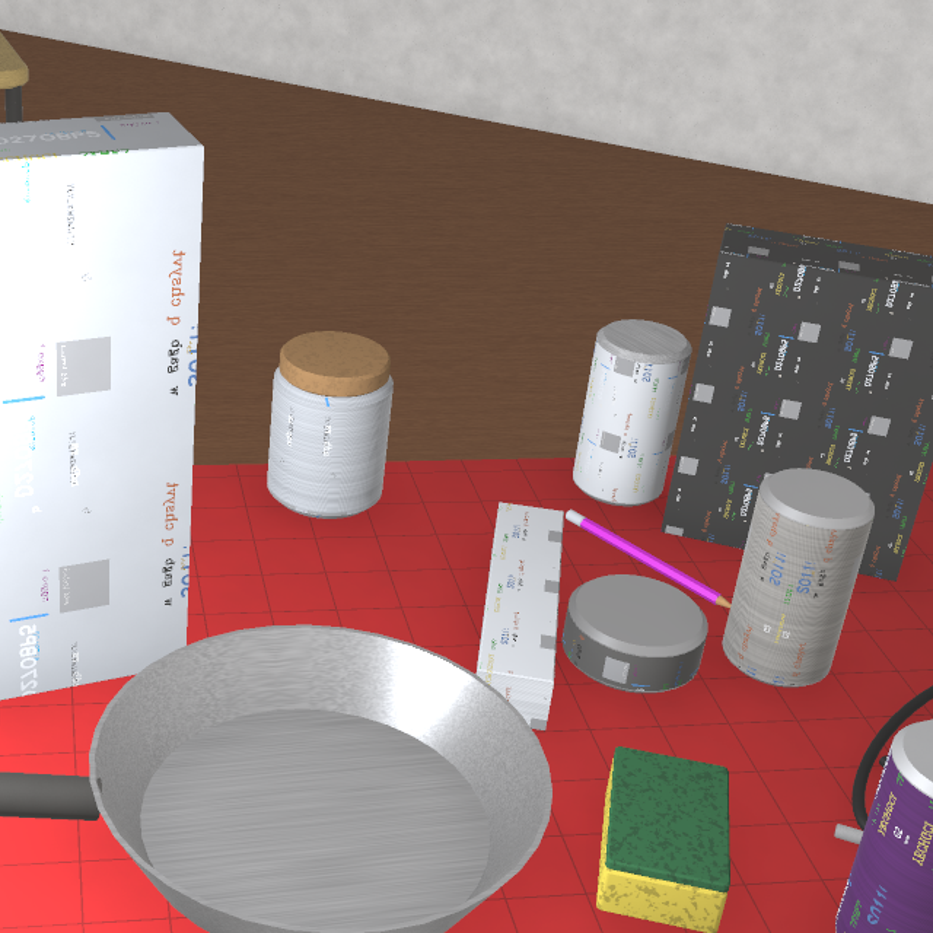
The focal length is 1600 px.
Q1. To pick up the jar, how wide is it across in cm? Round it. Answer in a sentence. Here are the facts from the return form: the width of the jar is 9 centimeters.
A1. The jar measures 9 centimeters across.

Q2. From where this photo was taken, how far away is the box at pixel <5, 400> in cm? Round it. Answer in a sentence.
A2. Seen from the camera, the box at pixel <5, 400> lies at a depth of 93 centimeters.

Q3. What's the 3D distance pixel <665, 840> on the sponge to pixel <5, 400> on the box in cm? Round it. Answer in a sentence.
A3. Measured point to point, pixel <665, 840> on the sponge and pixel <5, 400> on the box are 45 centimeters apart.

